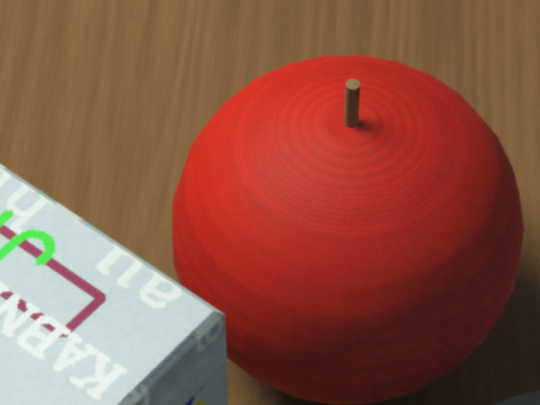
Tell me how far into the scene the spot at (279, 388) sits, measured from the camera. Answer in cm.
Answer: 38.3
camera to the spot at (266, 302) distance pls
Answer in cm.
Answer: 36.6
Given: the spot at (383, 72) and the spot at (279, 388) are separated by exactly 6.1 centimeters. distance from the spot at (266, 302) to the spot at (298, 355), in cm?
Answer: 1.2
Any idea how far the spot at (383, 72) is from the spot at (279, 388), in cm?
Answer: 6.1
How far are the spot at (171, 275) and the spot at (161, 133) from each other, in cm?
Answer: 3.8
